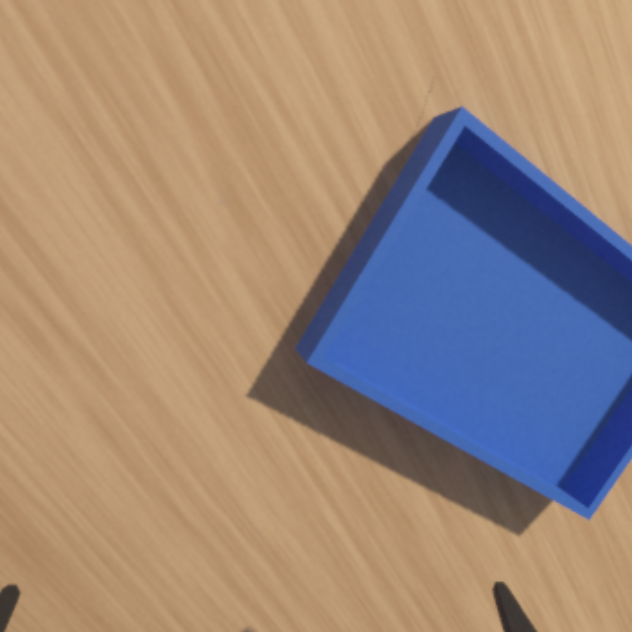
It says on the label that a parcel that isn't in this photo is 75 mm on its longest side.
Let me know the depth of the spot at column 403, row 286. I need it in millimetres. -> ~155 mm
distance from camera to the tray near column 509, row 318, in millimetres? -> ~165 mm
